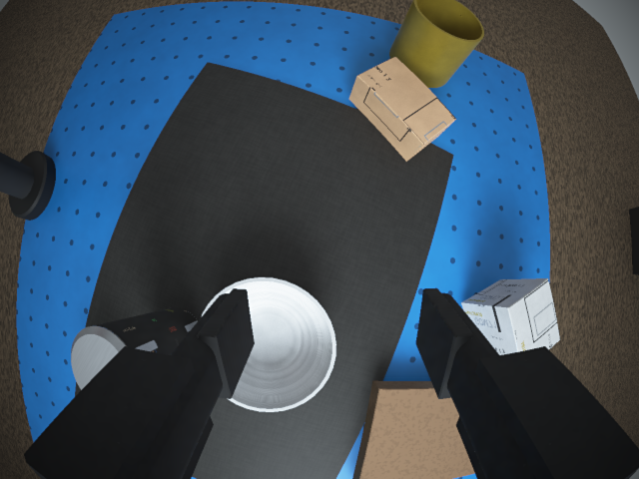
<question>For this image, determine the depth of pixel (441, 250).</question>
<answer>approx. 28.6 cm</answer>
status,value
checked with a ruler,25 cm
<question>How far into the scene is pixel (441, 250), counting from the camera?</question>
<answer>25 cm</answer>
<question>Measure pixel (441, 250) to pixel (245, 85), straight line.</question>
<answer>approx. 24.9 cm</answer>
